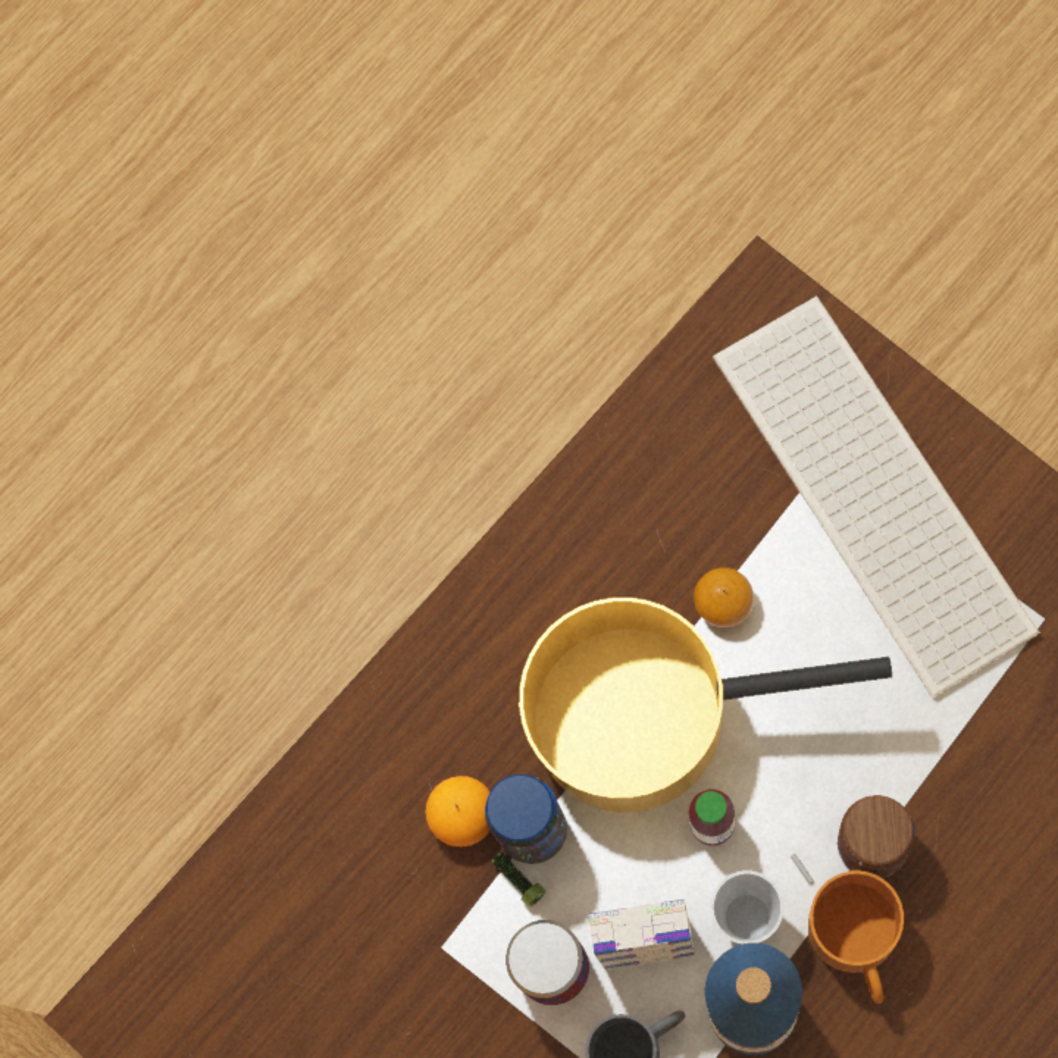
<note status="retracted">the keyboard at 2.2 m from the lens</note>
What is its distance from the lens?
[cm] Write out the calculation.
Actual span ≈ 13.1 cm
Opposite edges: (823, 529), (926, 462)
Apparent span = √((926 - 823)² + (529 - 462)²) = 123 px
Focal length ≈ 2370 px
Depth = focal length · actual span / apparent span = 2370 · 13.1 / 123 = 252.4 cm
